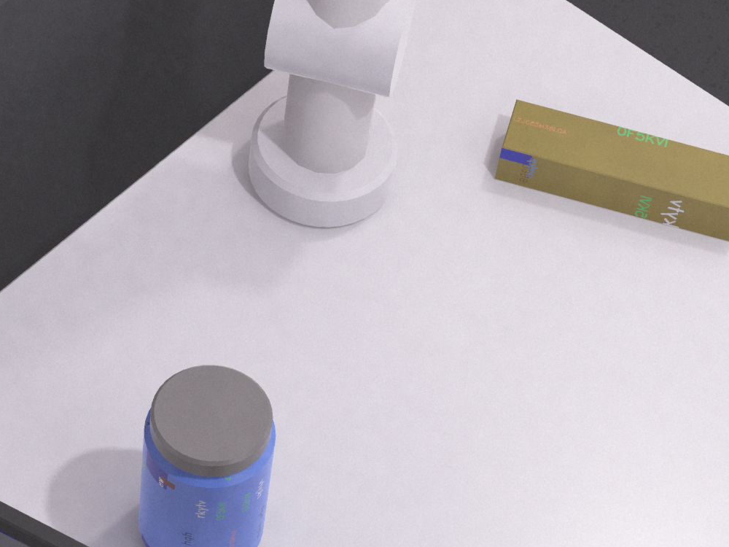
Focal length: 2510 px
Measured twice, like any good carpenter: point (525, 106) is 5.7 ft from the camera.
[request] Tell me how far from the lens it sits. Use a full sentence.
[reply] The range from the camera to point (525, 106) is 5.7 ft.
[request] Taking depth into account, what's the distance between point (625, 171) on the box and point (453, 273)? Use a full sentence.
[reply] Point (625, 171) on the box and point (453, 273) are 0.5 ft apart.
